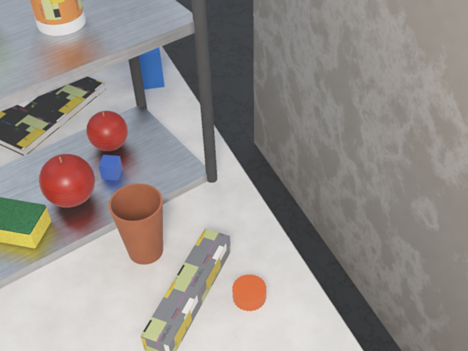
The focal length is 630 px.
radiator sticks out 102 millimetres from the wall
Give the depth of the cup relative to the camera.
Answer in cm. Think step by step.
Physical size ≈ 6.5 cm
Edges: (115, 224), (162, 224)
Size in the image = 162 − 115 = 47 px
Depth = focal length × physical size / size in the image = 630 × 6.5 / 47 = 87.1 cm
